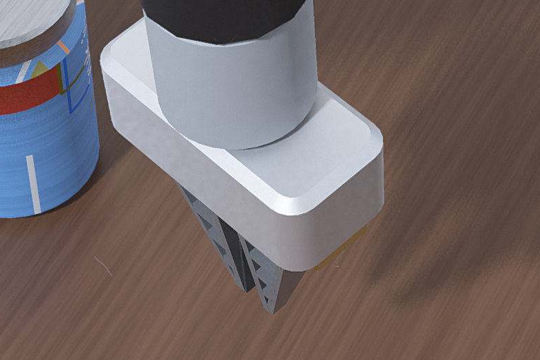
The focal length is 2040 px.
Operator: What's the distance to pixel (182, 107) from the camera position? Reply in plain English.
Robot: The z-distance from the camera to pixel (182, 107) is 0.608 m.
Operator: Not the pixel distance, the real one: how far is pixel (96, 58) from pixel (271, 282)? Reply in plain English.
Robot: The straight-line distance between pixel (96, 58) and pixel (271, 282) is 0.242 m.
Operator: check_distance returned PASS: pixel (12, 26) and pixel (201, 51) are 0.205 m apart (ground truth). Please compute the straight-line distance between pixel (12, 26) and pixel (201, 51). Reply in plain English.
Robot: As the crow flies, pixel (12, 26) to pixel (201, 51) is 0.205 m.
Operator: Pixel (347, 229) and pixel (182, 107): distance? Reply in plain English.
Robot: Taking depth into account, pixel (347, 229) and pixel (182, 107) are 0.068 m apart.
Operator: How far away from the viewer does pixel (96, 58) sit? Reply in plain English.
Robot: Pixel (96, 58) sits 0.904 m from the camera.
